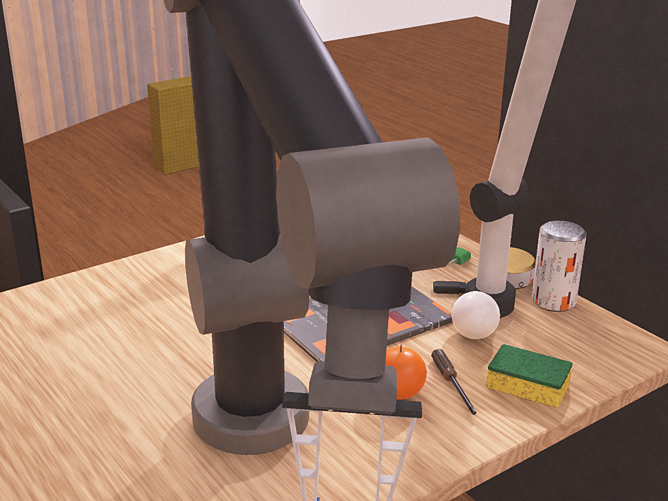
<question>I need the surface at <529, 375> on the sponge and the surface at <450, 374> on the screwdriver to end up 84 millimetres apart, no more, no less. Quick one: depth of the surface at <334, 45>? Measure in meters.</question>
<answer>Approximately 6.555 m</answer>
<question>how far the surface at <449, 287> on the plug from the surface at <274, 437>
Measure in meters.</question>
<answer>Approximately 0.448 m</answer>
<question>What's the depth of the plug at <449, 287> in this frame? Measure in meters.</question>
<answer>Approximately 1.388 m</answer>
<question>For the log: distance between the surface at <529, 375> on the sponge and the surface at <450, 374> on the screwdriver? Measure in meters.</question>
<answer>Approximately 0.101 m</answer>
